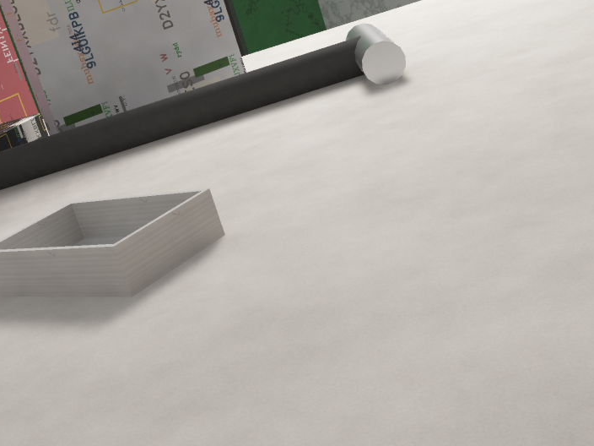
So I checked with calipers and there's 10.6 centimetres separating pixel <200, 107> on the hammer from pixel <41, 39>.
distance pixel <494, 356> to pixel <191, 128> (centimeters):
33.7
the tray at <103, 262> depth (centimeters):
29.4
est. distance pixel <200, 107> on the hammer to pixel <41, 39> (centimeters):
10.6
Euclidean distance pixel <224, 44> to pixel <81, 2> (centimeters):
8.5
